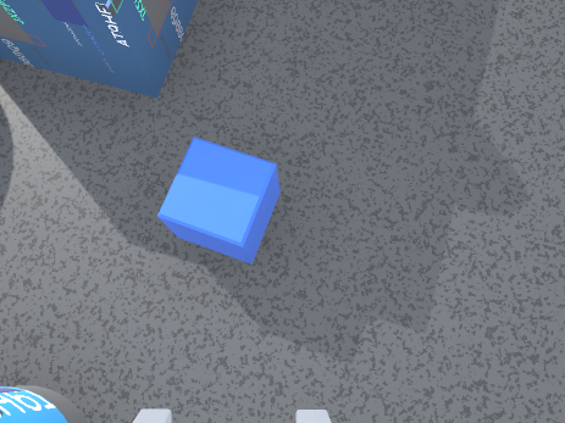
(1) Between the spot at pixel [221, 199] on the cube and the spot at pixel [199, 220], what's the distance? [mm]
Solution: about 11 millimeters
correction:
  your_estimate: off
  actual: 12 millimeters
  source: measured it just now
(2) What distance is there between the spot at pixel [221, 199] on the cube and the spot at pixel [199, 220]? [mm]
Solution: 12 millimeters
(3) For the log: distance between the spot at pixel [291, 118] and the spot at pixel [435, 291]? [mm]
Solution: about 108 millimeters
